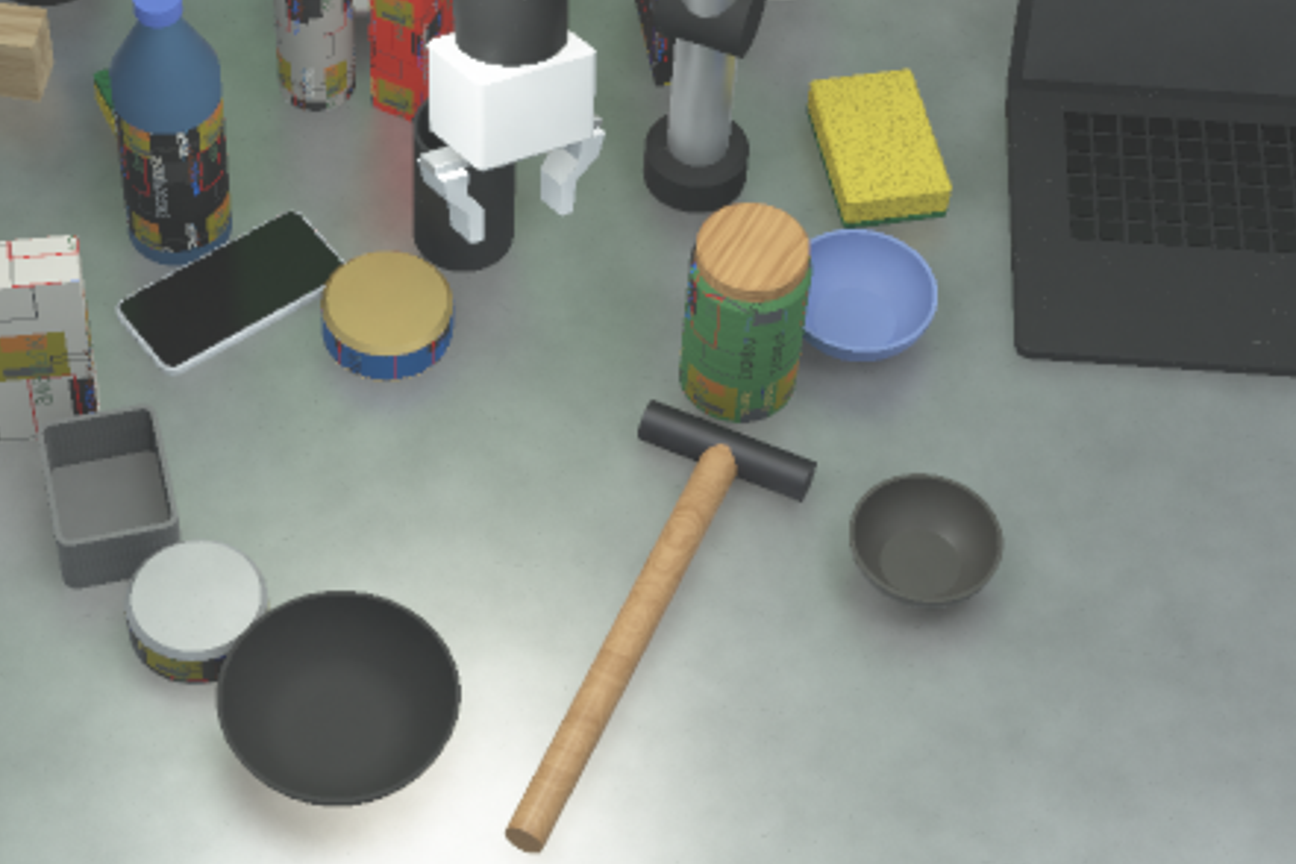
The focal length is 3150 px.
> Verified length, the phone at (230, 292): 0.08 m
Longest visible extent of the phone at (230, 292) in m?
0.08 m.
